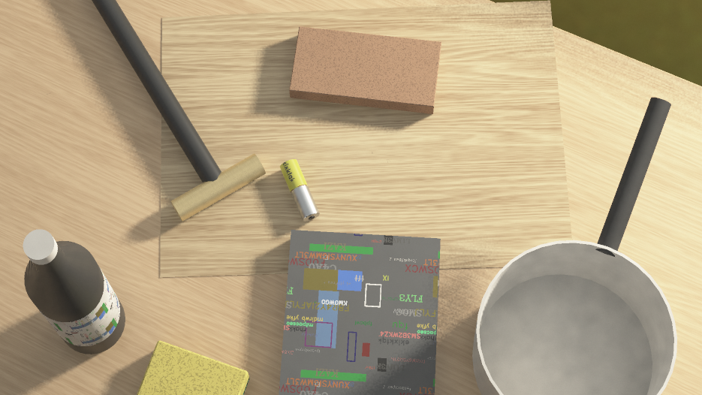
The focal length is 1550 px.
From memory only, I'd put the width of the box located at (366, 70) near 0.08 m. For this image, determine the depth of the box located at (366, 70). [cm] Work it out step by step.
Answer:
Real size ≈ 8.7 cm
Edge pixels: (361, 105), (369, 34)
Size in pixels = √((369 - 361)² + (105 - 34)²) = 71 px
Distance from the camera = focal length × real size / size in pixels = 1550 × 8.7 / 71 = 189.9 cm
